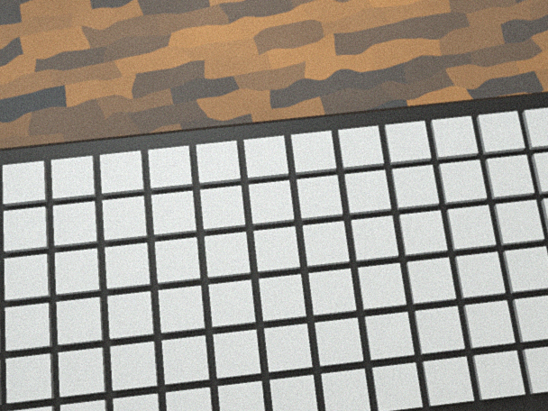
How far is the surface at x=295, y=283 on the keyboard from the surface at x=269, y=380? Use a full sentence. A string stretched from the surface at x=295, y=283 on the keyboard to the surface at x=269, y=380 would measure 3.7 centimetres.
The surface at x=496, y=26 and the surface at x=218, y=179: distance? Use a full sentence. The straight-line distance between the surface at x=496, y=26 and the surface at x=218, y=179 is 14.4 centimetres.
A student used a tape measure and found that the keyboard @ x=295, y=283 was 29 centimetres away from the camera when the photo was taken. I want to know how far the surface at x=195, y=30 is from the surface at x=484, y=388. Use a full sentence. Taking depth into account, the surface at x=195, y=30 and the surface at x=484, y=388 are 19.6 centimetres apart.
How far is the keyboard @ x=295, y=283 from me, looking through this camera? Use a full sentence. The range from the camera to the keyboard @ x=295, y=283 is 29 centimetres.
